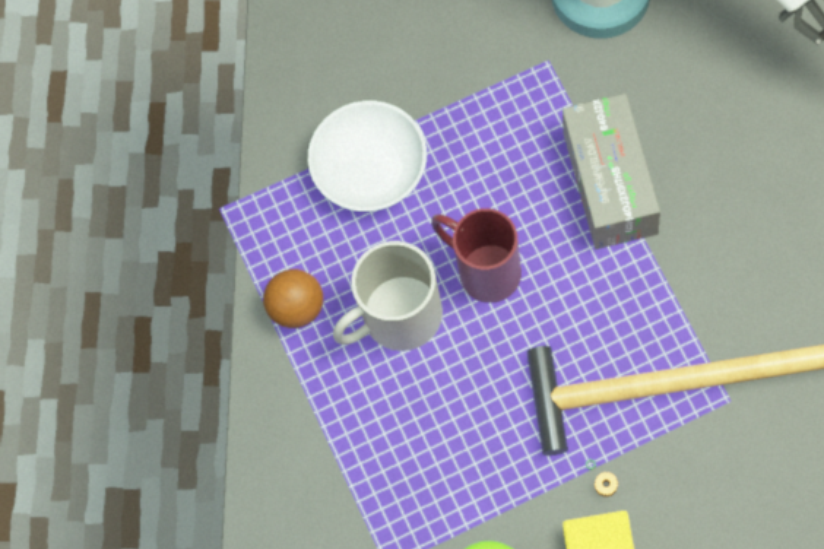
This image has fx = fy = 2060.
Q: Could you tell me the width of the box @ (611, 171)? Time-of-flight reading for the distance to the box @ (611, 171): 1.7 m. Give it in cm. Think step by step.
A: Distance from the camera ≈ 170.0 cm, as given
Edges: (576, 181), (645, 162)
Size in the image = √((645 - 576)² + (181 - 162)²) = 72 px
Physical size = distance from the camera × size in the image / focal length = 170.0 × 72 / 2060 = 5.9 cm
